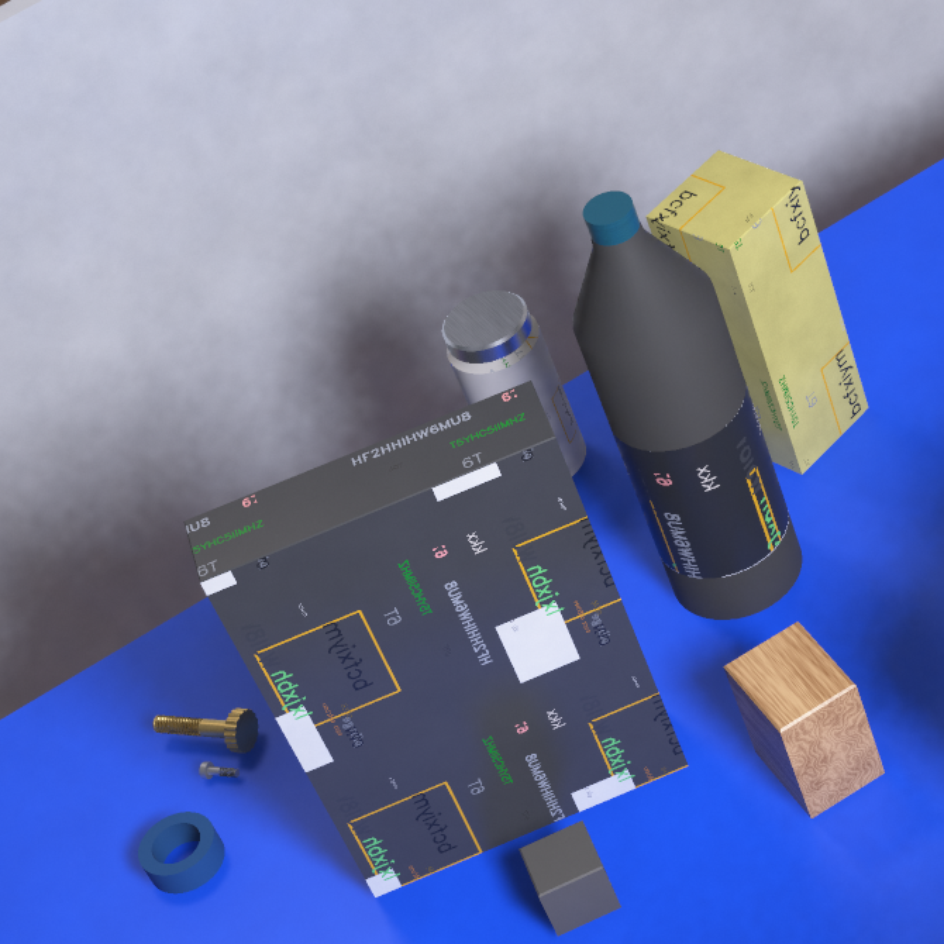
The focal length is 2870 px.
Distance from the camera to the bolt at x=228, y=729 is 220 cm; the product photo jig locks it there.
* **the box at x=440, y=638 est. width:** 25 cm
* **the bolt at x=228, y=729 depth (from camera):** 220 cm
